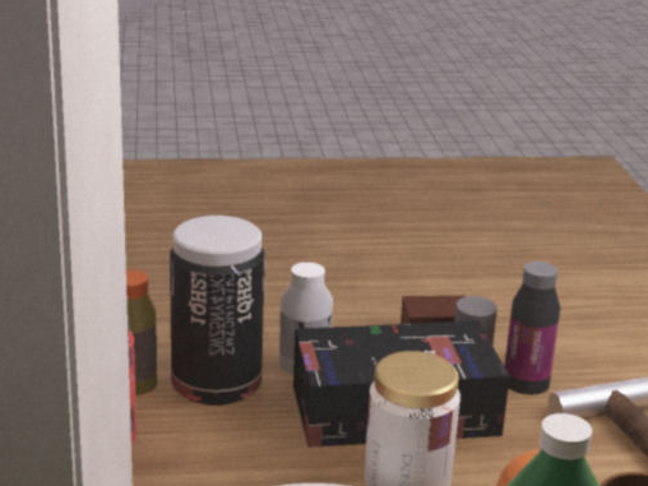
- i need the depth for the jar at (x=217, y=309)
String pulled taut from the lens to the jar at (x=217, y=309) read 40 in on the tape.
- 40 in
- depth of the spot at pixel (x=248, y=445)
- 39.8 in
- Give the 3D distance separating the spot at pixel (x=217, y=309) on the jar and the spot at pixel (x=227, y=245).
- 2.2 in
